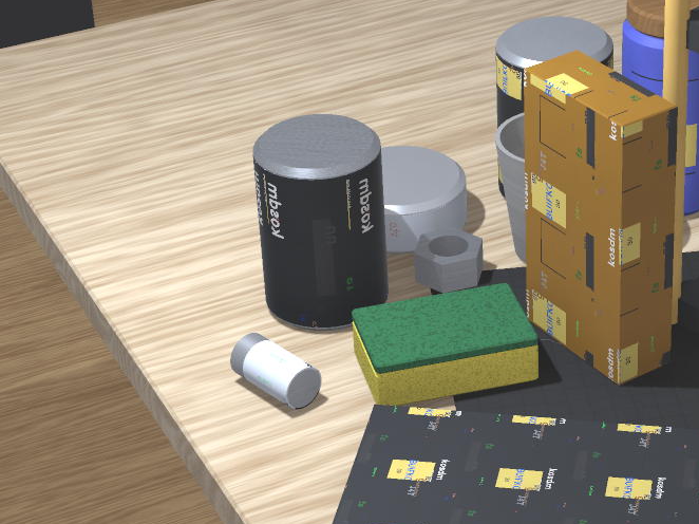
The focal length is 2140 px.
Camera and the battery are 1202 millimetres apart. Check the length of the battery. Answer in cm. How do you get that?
Distance from the camera ≈ 120.2 cm (as stated)
Edges: (235, 345), (316, 396)
Apparent span = √((316 − 235)² + (396 − 345)²) = 96 px
Real span = distance from the camera × apparent span ÷ focal length = 120.2 × 96 ÷ 2140 = 5.4 cm
